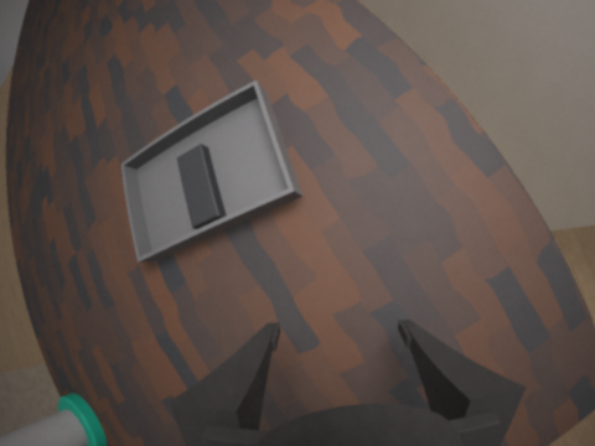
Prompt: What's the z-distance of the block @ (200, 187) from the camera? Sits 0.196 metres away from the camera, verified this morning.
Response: 0.196 metres

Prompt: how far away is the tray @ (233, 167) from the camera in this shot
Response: 0.203 metres

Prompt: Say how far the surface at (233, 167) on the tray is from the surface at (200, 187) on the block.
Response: 0.026 metres

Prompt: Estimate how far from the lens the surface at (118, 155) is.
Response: 0.246 metres

